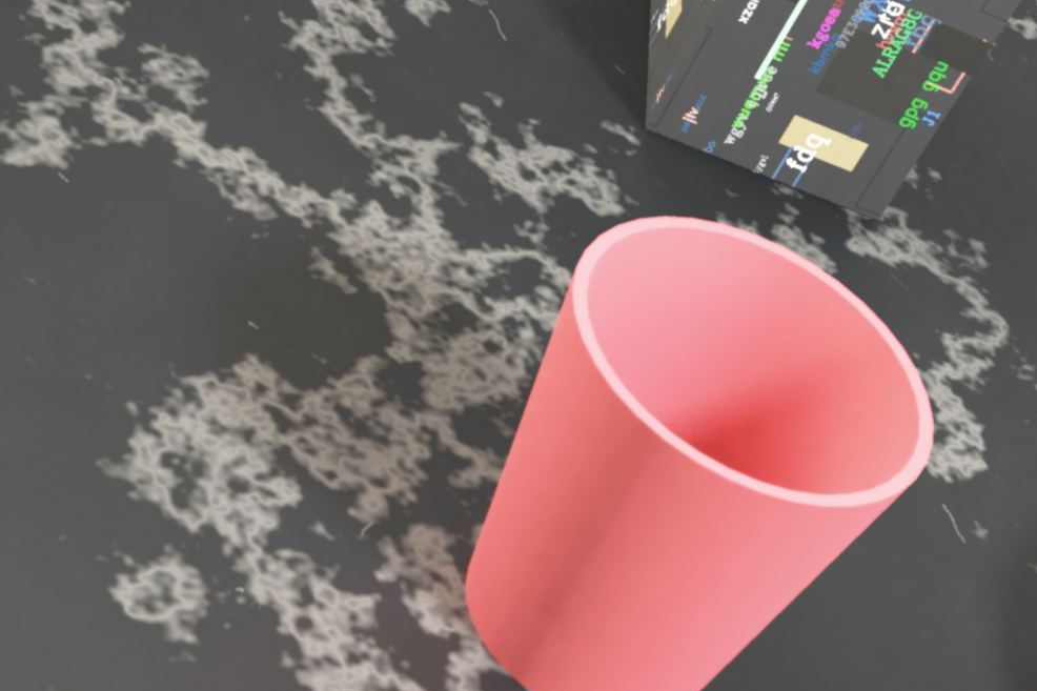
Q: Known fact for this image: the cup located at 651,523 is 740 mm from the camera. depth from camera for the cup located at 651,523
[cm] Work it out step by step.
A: Depth ≈ 74.0 cm, as given
Answer: 74.0 cm
